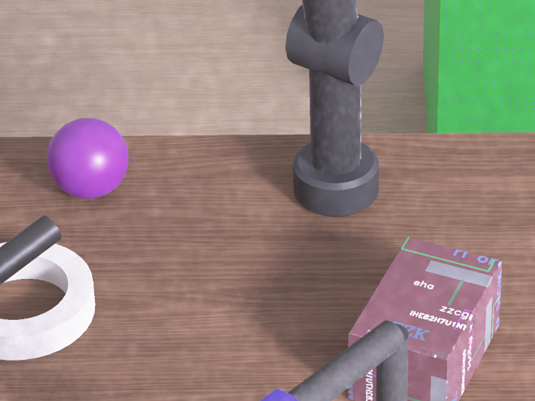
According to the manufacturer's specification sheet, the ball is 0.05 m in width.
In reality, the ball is 0.05 m wide.
